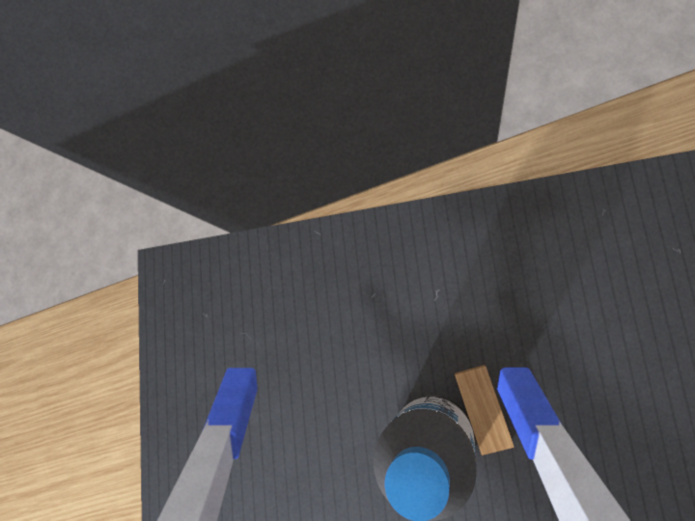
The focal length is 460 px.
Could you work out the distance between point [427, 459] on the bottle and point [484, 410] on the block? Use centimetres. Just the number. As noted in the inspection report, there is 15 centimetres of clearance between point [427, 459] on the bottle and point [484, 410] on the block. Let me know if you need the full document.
15
